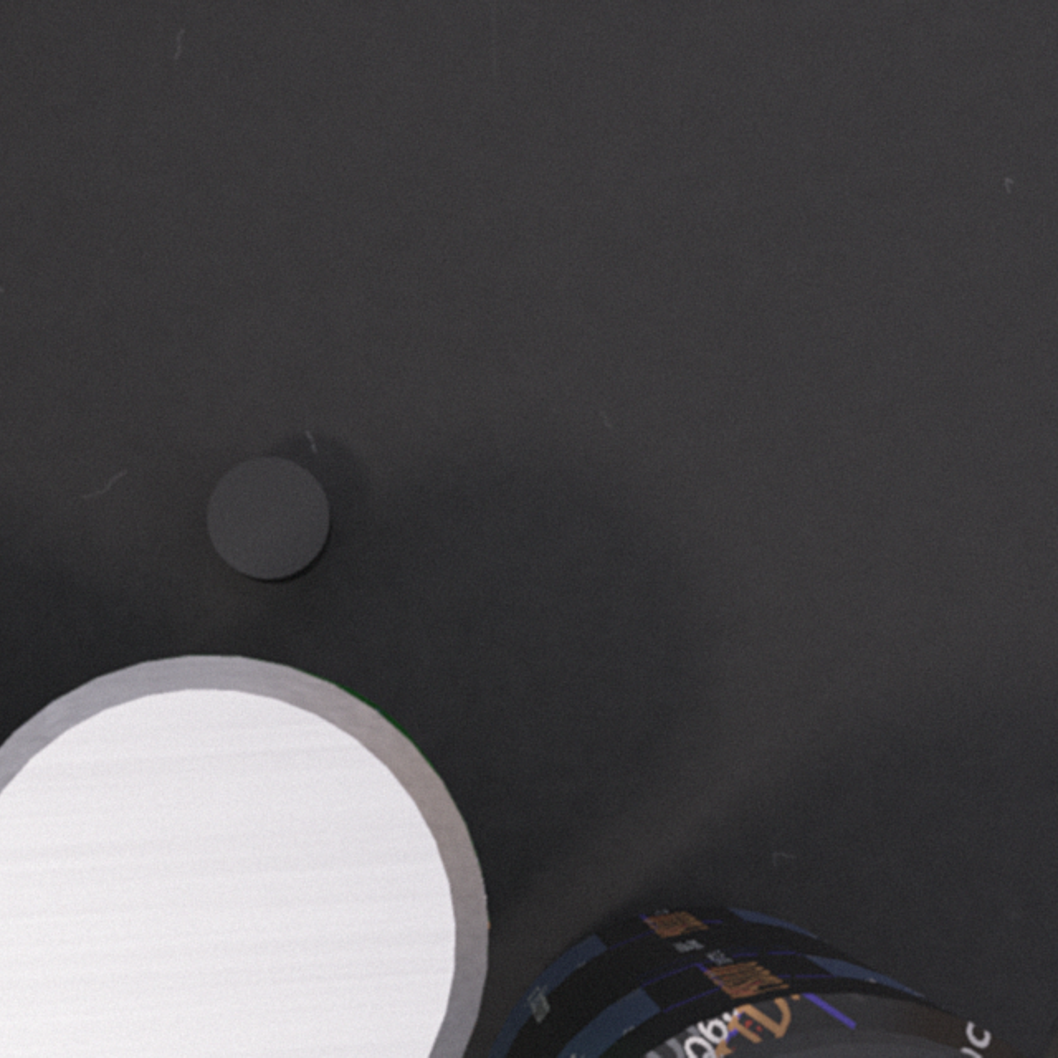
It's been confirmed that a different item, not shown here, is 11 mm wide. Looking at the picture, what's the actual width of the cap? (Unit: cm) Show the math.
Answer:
Depth: about 36.8 cm
Edge pixels: (225, 475), (315, 565)
Span in pixels = sqrt((315 - 225)^2 + (565 - 475)^2) = 127 px
Focal length: about 2270 px
Physical span = depth * span in pixels / focal length = 36.8 * 127 / 2270 = 2.1 cm
